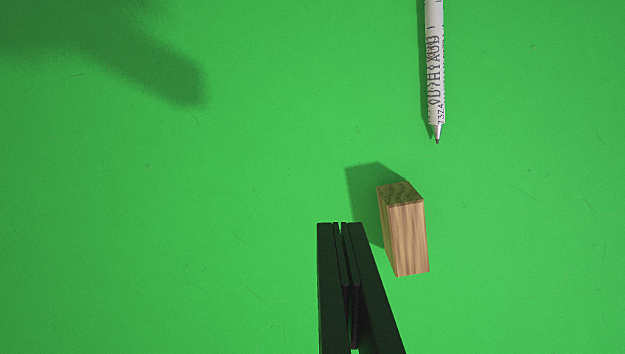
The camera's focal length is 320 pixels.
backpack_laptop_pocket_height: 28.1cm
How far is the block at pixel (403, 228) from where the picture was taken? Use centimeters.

19.7cm.

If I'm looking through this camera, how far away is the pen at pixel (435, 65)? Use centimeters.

Estimated at 19cm.

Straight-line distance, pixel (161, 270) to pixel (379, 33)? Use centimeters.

23.1cm

